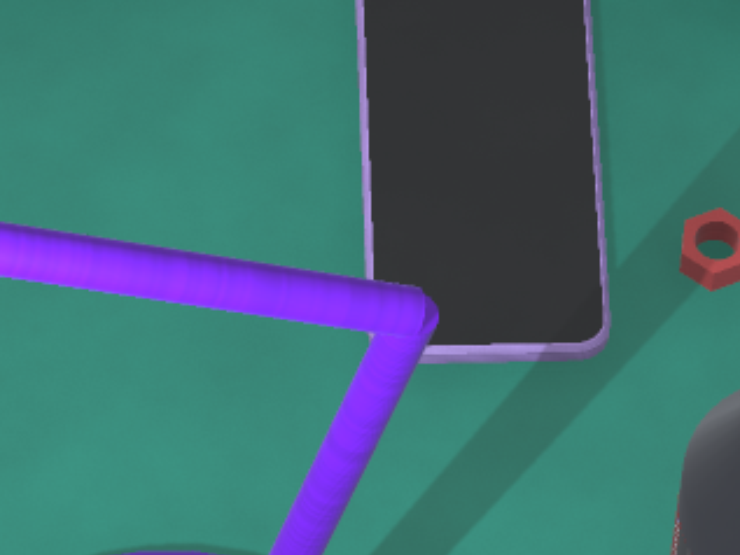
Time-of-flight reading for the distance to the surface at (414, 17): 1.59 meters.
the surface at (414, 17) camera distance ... 1.59 meters.
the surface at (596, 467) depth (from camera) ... 1.52 meters.
